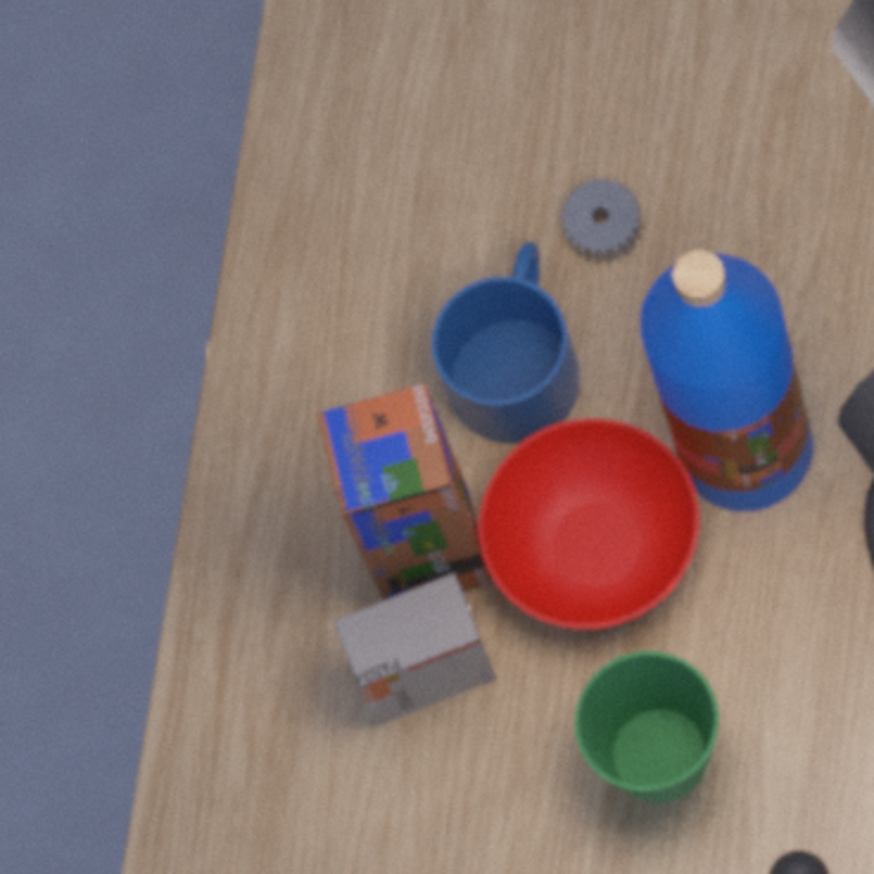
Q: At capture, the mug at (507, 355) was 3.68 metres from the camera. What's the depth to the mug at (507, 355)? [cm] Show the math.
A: Depth = 368.0 cm (given)
No estimate is needed, so the answer is 368.0 cm.
